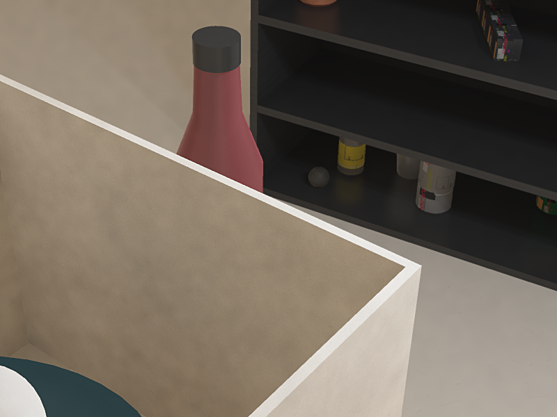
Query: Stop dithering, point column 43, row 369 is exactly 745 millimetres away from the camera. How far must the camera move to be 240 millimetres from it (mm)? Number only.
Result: 505
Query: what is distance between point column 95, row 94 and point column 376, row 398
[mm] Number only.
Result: 2349
